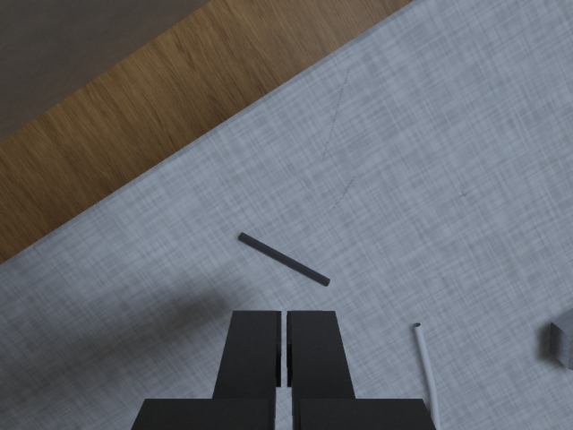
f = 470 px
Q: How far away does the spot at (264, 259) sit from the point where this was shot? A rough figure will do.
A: About 19cm
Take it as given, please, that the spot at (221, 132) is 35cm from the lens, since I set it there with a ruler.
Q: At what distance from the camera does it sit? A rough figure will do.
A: 35cm
